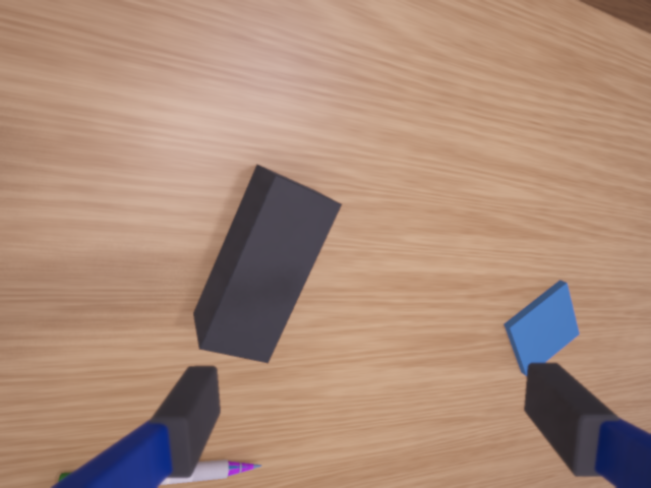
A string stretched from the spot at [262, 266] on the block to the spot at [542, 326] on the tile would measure 303 mm.
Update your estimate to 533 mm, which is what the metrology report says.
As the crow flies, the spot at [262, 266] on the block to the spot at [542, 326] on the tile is 533 mm.
